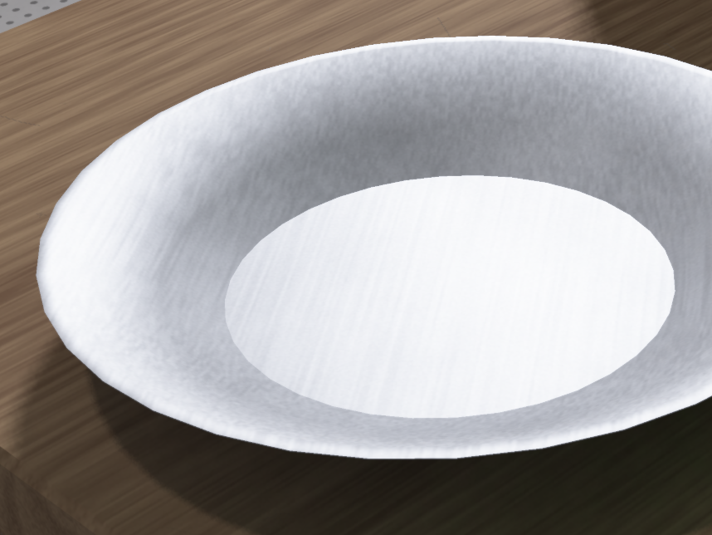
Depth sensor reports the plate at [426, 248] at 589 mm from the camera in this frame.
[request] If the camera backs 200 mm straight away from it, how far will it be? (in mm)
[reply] 789 mm
